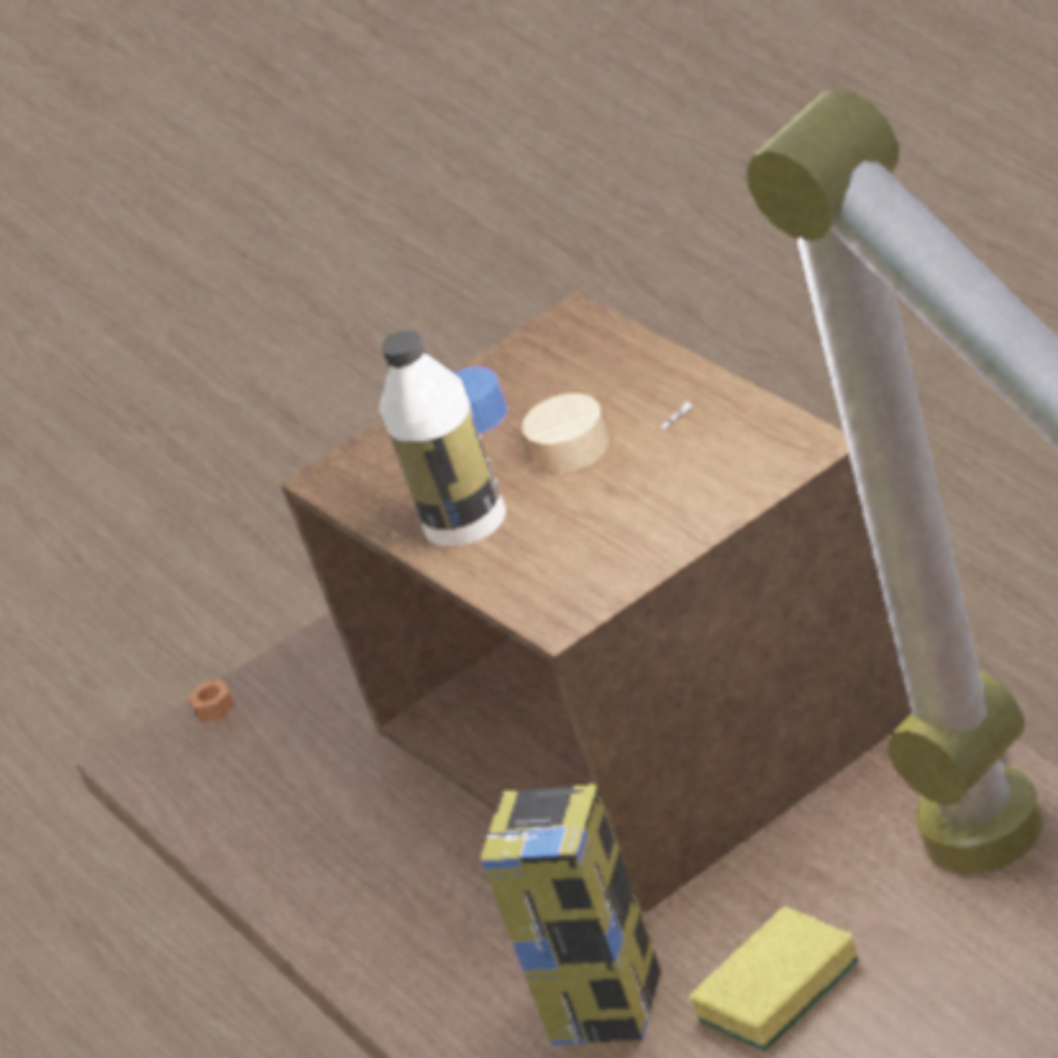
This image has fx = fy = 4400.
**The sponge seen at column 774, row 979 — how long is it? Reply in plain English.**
The true length of the sponge seen at column 774, row 979, not its pixel size, is 0.11 meters.

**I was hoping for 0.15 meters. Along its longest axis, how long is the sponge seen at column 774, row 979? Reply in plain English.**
The longest visible dimension of the sponge seen at column 774, row 979 is 0.11 meters.

